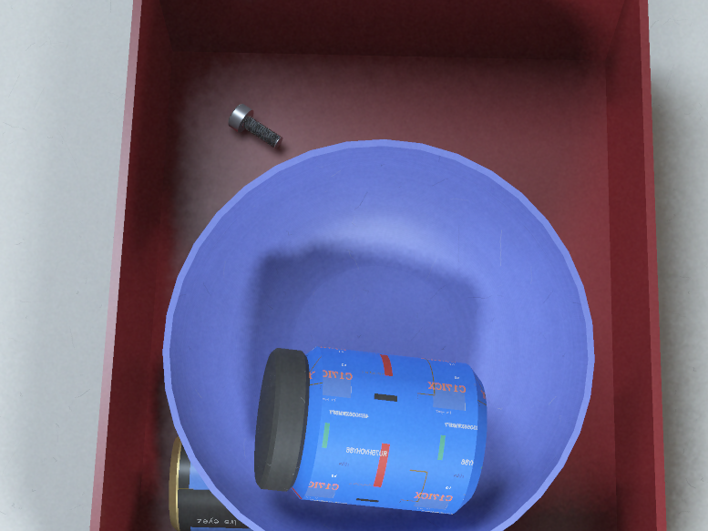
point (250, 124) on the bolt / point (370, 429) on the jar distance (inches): 10
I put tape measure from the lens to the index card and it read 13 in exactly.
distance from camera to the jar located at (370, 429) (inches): 27
